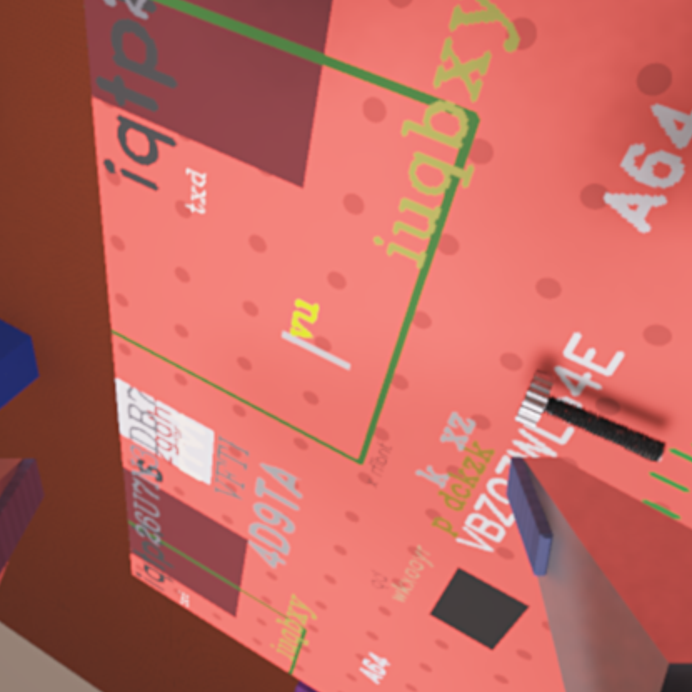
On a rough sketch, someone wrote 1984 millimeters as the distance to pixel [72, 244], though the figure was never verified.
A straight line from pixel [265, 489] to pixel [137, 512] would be 107 millimeters long.
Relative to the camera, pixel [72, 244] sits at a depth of 1614 millimeters.
